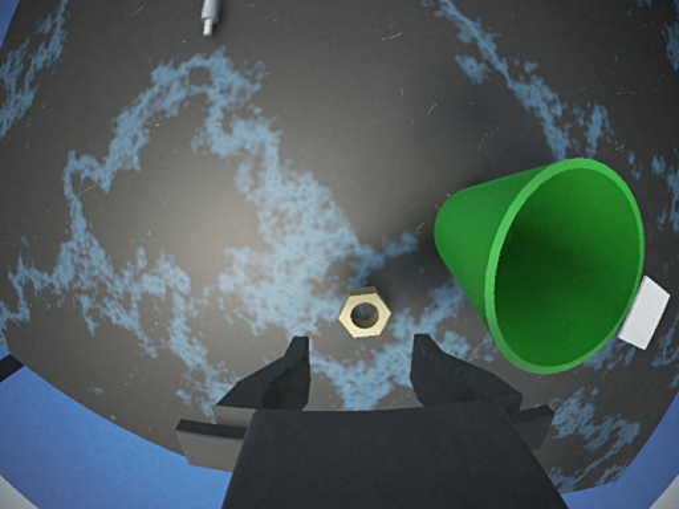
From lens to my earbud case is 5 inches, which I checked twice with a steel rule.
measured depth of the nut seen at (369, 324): 7.2 inches
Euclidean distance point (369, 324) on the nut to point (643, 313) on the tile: 10.1 inches
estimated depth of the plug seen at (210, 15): 5.6 inches
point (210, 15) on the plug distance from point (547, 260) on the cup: 9.4 inches
